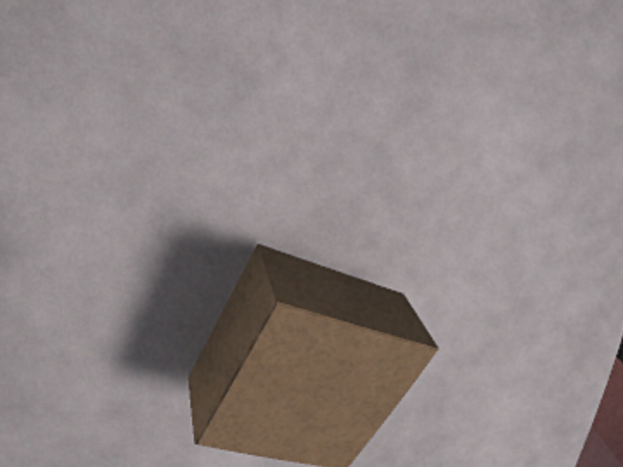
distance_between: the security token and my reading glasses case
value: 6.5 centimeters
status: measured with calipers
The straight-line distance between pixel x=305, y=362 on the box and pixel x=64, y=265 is 9.6 centimeters.
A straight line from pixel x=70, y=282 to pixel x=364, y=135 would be 12.3 centimeters long.
